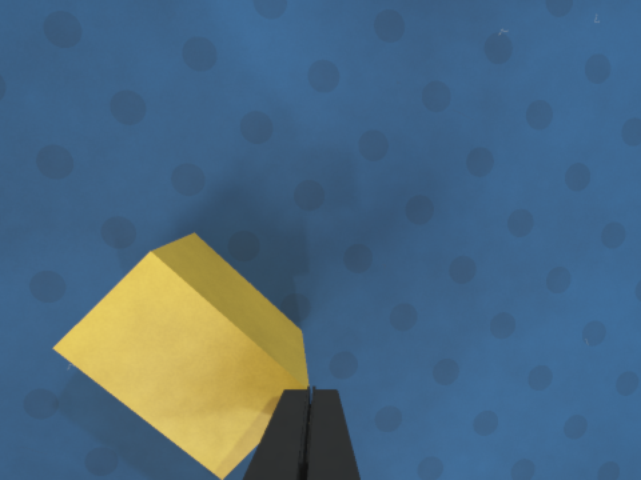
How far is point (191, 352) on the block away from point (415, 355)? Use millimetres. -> 107 millimetres
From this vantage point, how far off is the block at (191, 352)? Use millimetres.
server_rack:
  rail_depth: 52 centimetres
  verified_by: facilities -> 116 millimetres
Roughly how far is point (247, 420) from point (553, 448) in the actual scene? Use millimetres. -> 167 millimetres
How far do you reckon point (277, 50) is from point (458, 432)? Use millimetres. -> 194 millimetres
